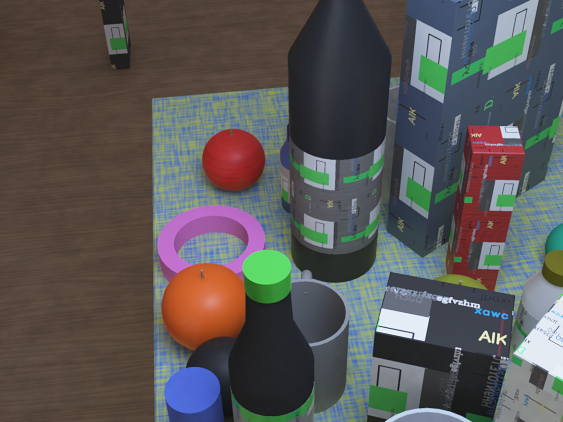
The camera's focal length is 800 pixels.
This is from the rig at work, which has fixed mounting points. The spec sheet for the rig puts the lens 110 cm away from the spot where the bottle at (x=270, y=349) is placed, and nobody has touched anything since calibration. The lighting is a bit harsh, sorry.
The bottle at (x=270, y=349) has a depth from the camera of 110 cm.
